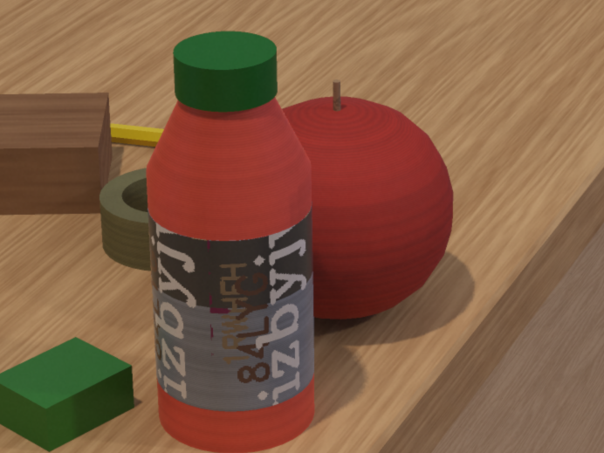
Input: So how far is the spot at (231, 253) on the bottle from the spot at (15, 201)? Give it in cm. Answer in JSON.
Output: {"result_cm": 19.8}
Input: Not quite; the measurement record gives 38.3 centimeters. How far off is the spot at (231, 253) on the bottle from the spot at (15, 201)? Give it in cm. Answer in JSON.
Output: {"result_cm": 38.3}
